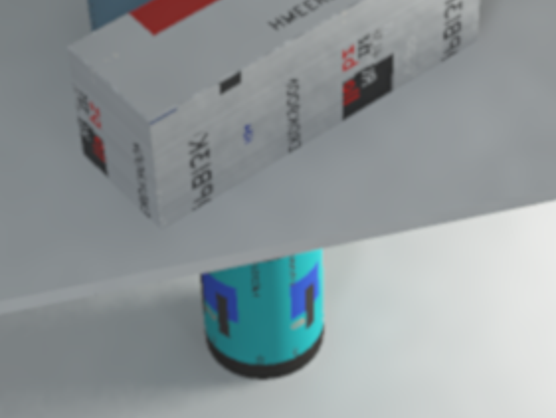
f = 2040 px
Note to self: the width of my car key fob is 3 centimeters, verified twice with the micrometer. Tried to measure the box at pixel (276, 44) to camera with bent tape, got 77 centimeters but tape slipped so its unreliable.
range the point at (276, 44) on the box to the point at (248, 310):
23 centimeters
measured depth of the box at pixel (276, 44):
93 centimeters
